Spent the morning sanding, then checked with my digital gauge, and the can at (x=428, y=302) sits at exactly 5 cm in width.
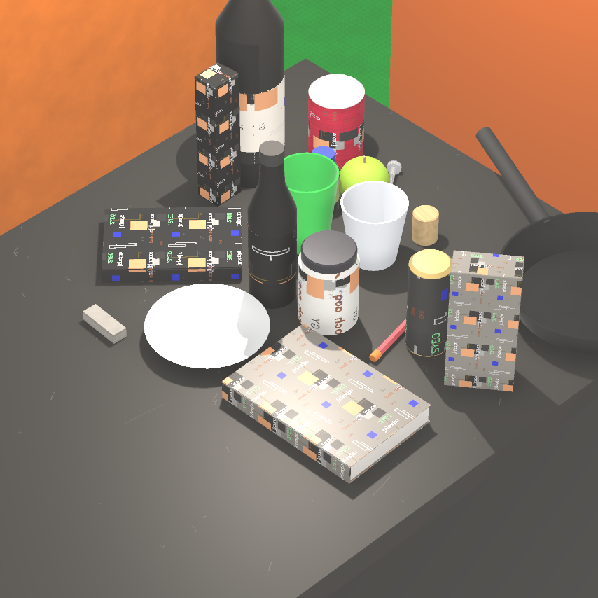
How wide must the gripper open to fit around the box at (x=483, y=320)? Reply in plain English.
8 cm wide.

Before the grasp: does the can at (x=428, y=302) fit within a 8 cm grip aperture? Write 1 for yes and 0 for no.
1

